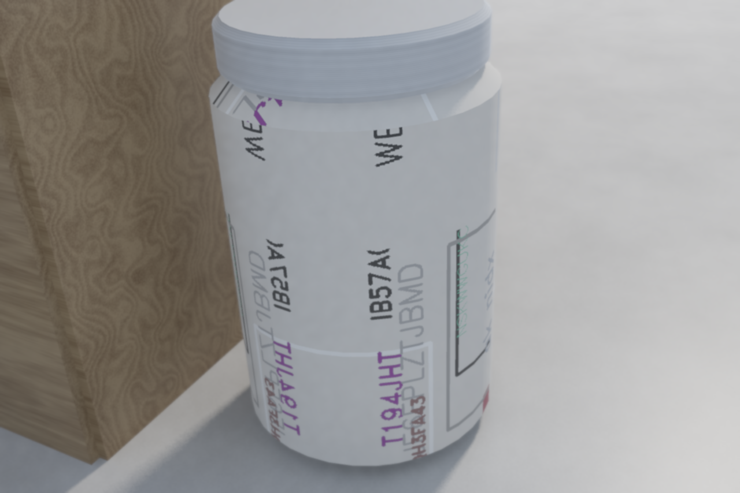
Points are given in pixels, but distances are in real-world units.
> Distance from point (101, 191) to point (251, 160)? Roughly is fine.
2 inches.
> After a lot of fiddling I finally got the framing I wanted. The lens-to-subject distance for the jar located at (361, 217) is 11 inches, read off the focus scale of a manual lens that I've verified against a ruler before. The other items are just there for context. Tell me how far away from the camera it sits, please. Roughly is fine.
11 inches.
